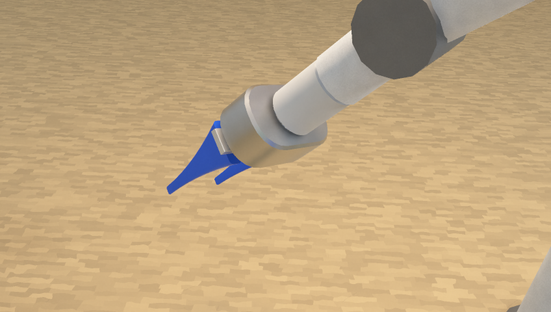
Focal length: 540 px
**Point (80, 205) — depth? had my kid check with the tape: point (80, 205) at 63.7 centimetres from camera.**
63.7 centimetres

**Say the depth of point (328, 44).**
approx. 116.9 centimetres

